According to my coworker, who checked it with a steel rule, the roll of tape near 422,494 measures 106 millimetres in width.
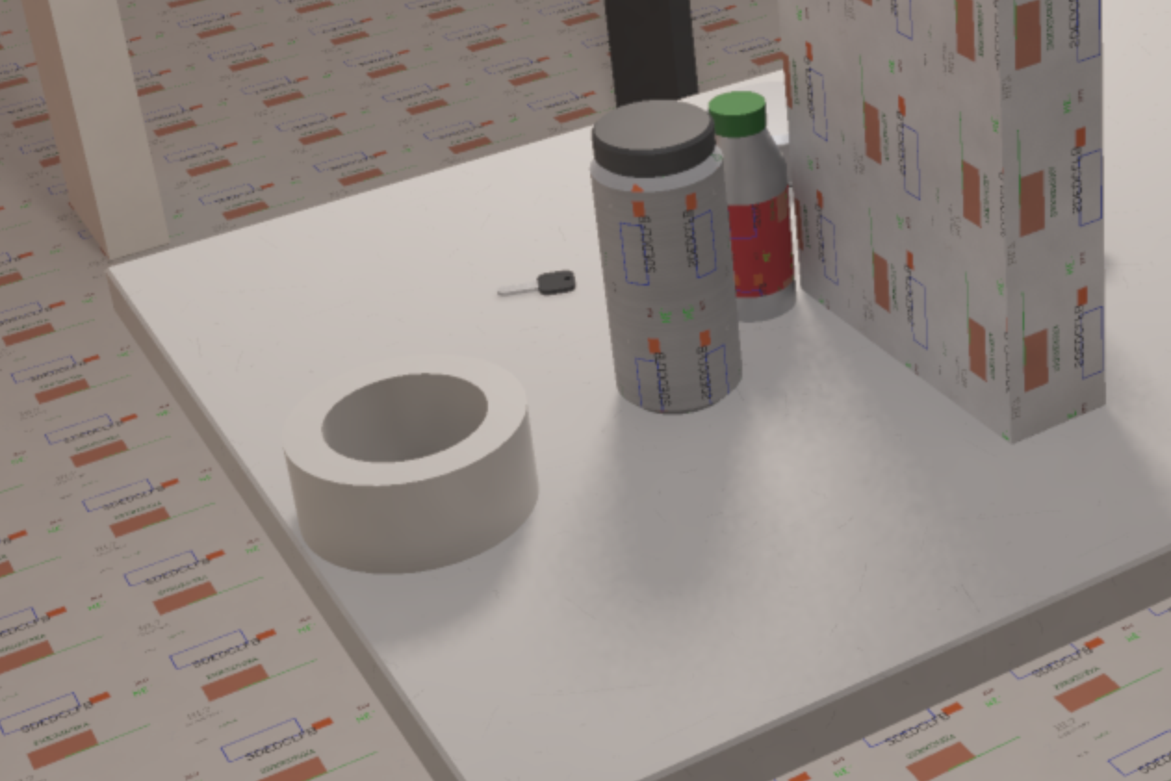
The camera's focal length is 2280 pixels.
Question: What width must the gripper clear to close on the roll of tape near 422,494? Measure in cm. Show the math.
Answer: True size ≈ 10.6 cm (your figure)
No estimate is needed, so the answer is 10.6 cm.
